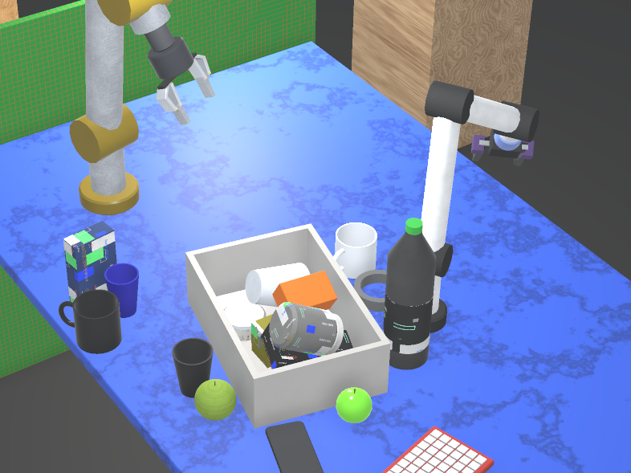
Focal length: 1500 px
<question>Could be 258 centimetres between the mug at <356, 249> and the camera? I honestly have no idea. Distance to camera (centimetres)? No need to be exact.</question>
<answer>about 296 centimetres</answer>
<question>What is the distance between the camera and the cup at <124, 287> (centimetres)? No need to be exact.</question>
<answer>about 284 centimetres</answer>
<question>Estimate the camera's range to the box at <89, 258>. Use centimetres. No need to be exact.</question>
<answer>about 284 centimetres</answer>
